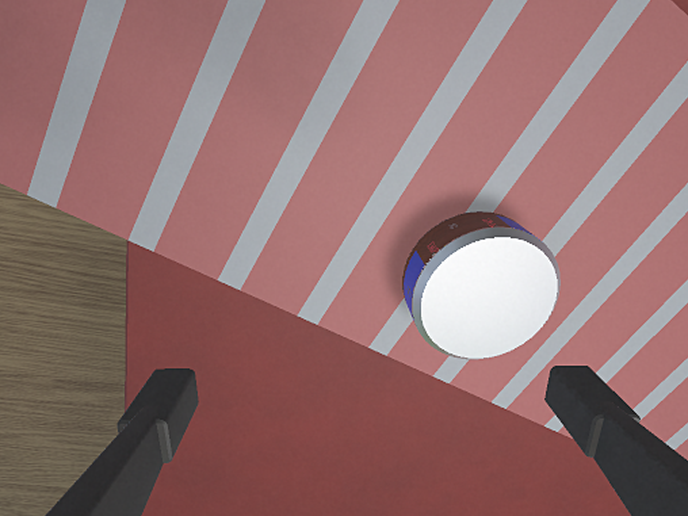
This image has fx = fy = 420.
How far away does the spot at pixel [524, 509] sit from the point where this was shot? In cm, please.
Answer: 36.8
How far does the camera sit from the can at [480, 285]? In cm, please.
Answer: 22.6
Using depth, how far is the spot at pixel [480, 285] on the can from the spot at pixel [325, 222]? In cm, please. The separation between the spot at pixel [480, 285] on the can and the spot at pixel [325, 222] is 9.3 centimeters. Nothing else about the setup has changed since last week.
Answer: 9.3
